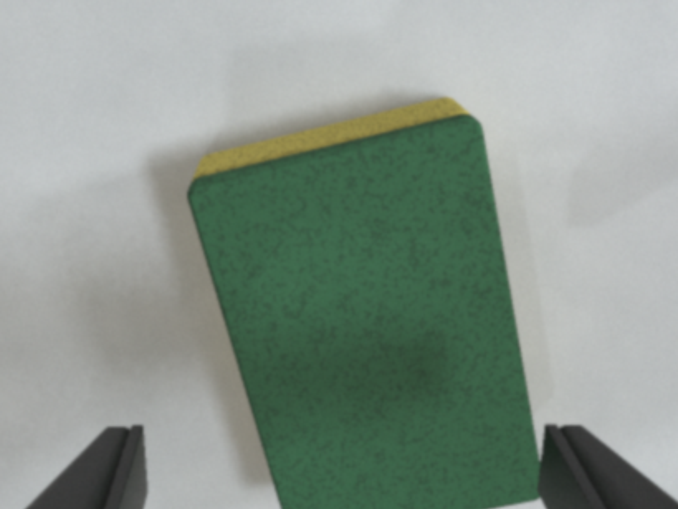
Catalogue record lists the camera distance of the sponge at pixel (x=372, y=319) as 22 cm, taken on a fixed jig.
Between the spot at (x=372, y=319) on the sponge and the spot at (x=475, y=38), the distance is 8.7 cm.
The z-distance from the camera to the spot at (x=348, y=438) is 23.4 cm.
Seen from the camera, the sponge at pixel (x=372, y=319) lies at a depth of 22 cm.
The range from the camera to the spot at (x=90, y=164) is 23.2 cm.
